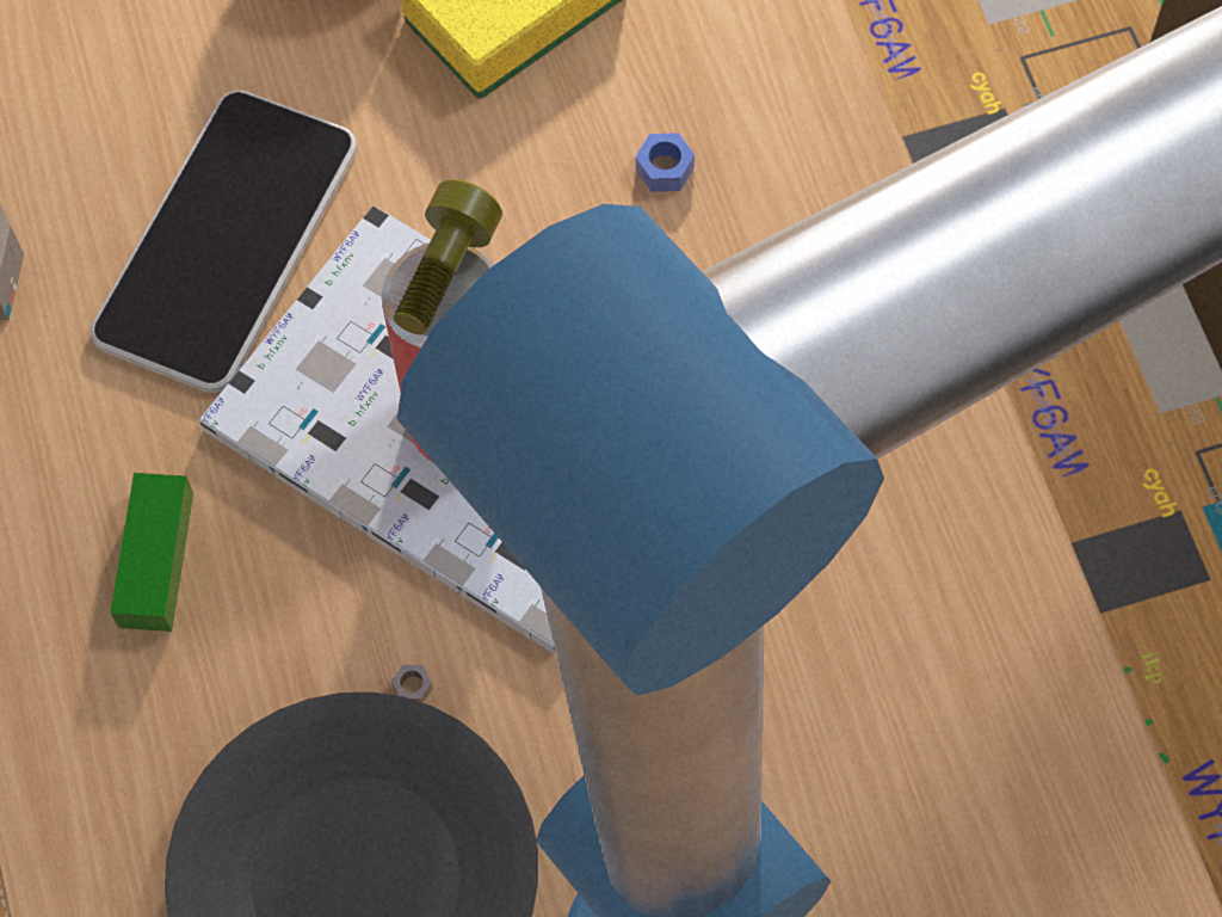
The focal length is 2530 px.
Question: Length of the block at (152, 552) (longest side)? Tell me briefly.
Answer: around 7.3 cm

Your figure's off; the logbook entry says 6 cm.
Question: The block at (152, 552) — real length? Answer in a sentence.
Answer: It's 6 cm long.

